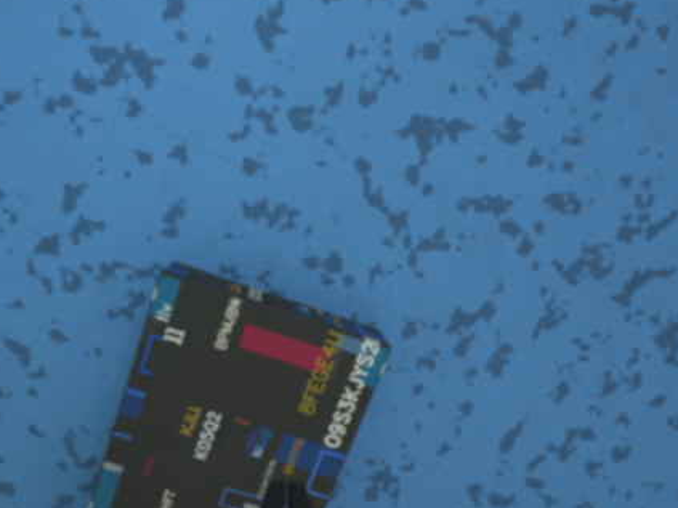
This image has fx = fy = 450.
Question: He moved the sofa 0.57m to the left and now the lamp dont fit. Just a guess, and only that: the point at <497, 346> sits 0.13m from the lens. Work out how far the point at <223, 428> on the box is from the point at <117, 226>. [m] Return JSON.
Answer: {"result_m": 0.092}

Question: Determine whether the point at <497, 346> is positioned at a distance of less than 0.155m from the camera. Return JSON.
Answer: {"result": false}

